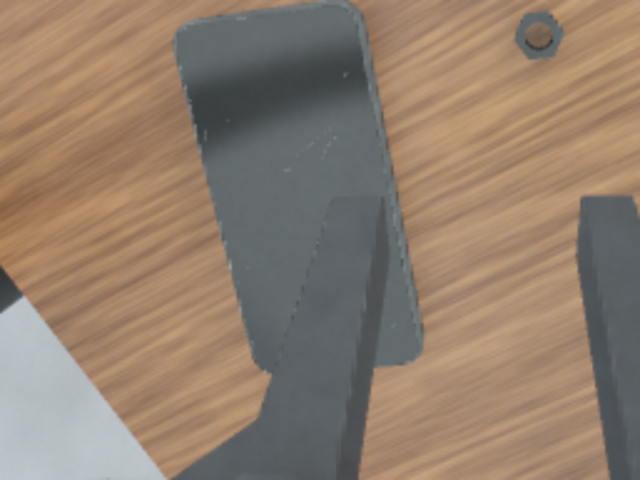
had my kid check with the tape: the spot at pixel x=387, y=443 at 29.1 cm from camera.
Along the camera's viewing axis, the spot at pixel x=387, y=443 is 29.1 cm out.
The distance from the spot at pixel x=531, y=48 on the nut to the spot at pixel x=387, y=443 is 15.7 cm.
